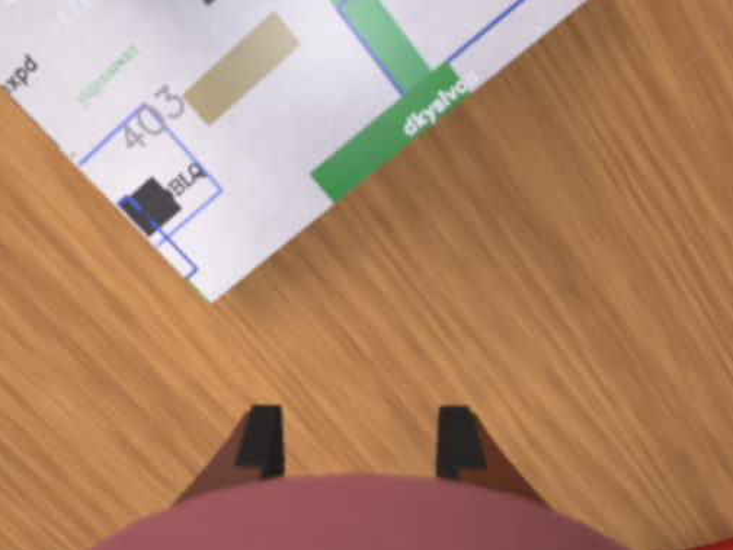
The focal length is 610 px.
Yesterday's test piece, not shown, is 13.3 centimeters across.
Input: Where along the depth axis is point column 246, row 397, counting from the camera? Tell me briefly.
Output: Its depth is about 17.6 centimeters.
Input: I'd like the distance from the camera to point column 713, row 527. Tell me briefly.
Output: I'd say 19.4 centimeters.
